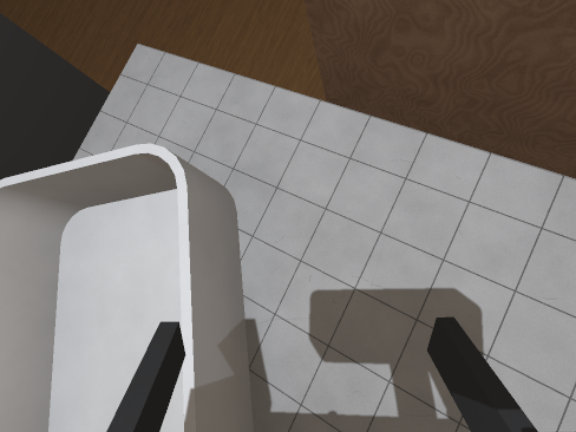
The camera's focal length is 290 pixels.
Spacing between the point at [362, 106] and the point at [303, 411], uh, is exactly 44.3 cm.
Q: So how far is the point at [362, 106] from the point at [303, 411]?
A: 44.3 cm
